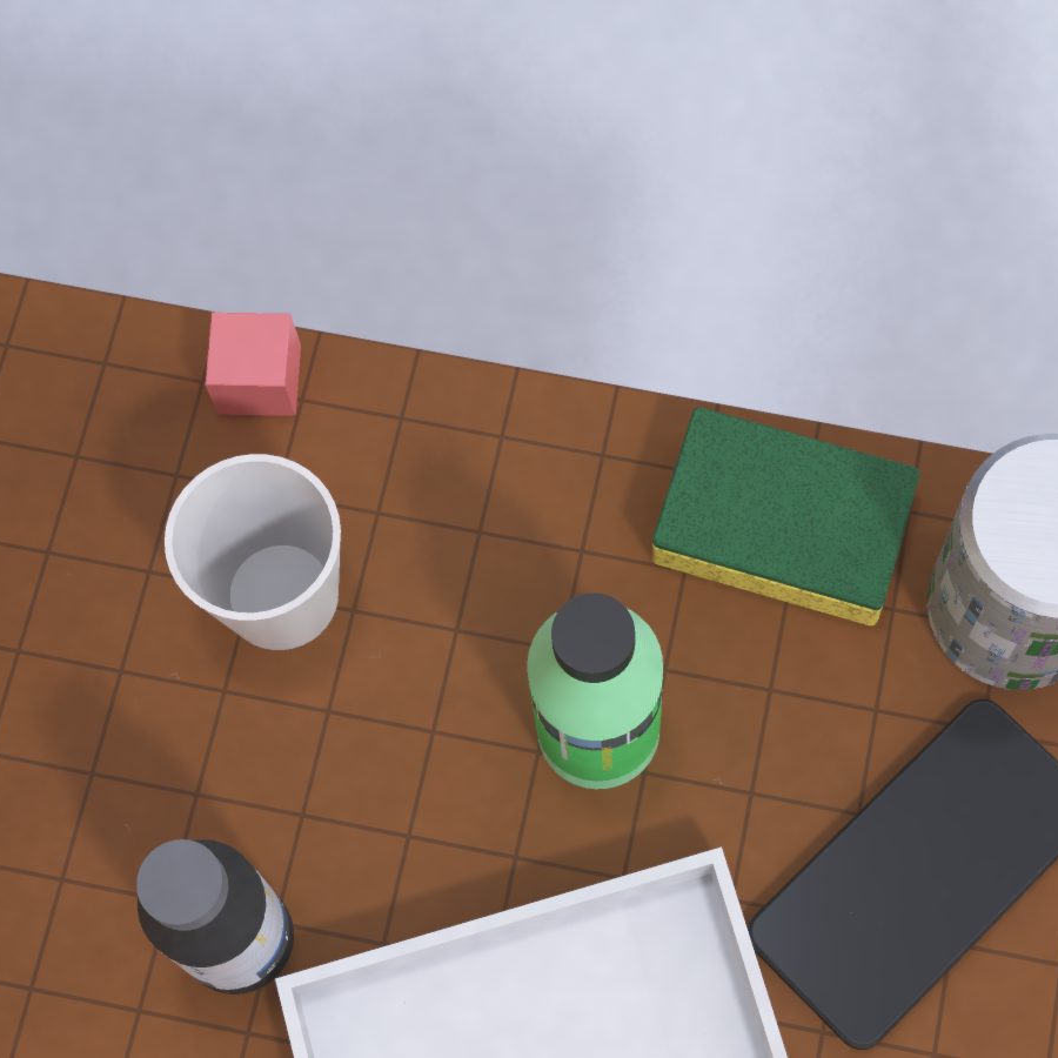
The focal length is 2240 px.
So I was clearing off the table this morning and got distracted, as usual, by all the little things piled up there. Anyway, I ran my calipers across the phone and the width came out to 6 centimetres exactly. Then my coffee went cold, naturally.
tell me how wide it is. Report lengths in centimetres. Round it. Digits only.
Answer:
6
